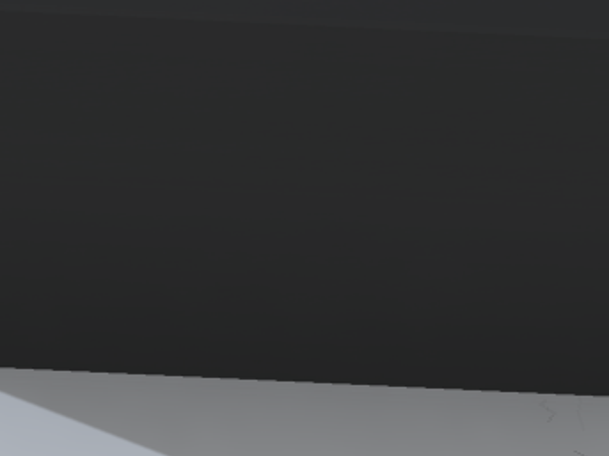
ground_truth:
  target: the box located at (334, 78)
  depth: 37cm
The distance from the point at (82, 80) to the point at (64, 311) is 3cm.
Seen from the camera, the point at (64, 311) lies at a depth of 39cm.
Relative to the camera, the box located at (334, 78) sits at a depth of 37cm.
